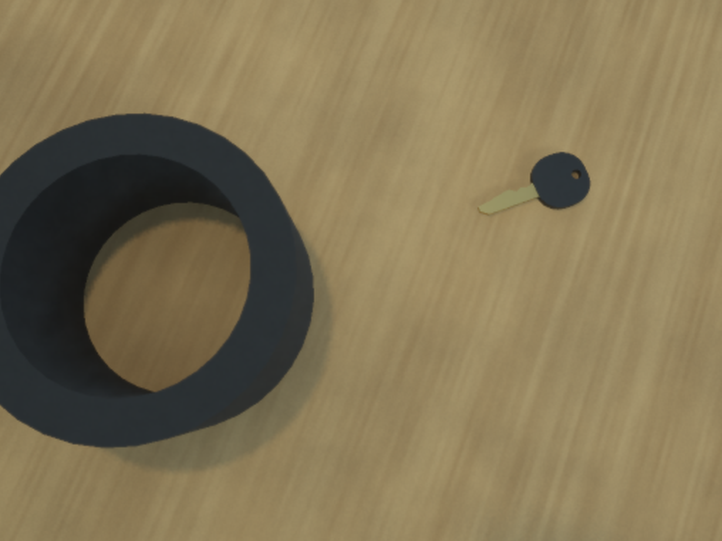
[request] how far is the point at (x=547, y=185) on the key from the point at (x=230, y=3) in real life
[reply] Straight line: 15.7 cm.
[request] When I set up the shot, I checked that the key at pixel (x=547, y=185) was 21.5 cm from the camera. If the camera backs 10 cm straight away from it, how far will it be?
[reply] That would be 31.5 cm.
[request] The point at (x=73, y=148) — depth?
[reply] The depth is 17.5 cm.
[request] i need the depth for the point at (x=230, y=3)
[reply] That's 23.8 cm.
